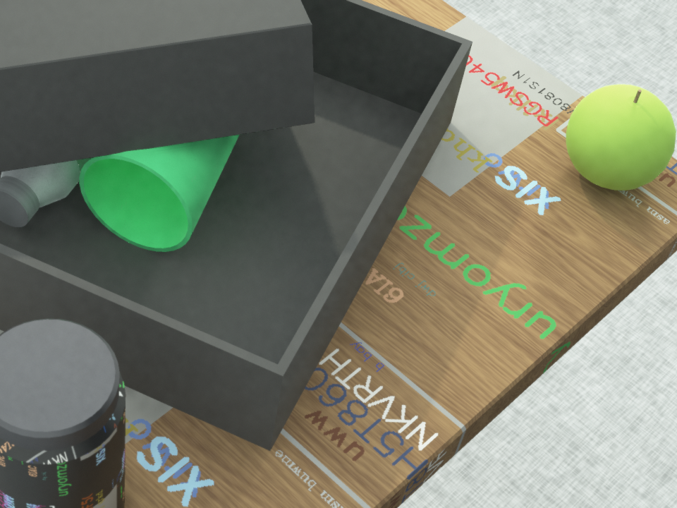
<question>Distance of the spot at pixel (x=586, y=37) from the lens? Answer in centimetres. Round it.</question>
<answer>225 cm, roughly.</answer>
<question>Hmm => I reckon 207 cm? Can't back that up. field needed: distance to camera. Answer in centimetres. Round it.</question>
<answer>Roughly 225 cm.</answer>
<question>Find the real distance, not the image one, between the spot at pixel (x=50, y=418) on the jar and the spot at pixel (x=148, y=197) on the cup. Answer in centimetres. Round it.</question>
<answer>About 27 cm apart.</answer>
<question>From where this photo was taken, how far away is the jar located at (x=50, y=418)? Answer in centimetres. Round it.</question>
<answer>I'd estimate 60 cm.</answer>
